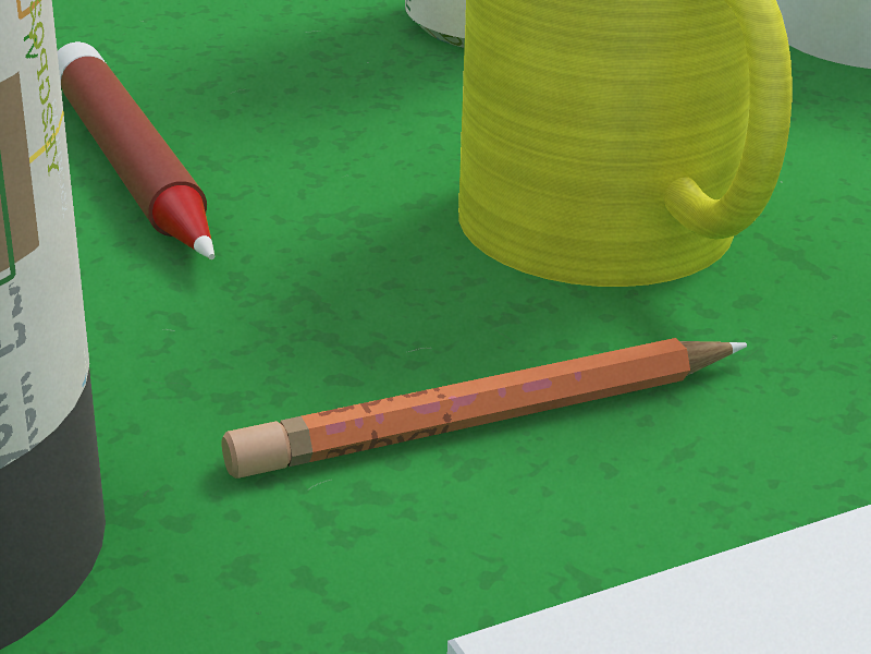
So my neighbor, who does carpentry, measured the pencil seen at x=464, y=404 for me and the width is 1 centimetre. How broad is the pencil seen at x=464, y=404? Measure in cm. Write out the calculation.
True span ~ 1.0 cm, as given
So the width is 1.0 cm.
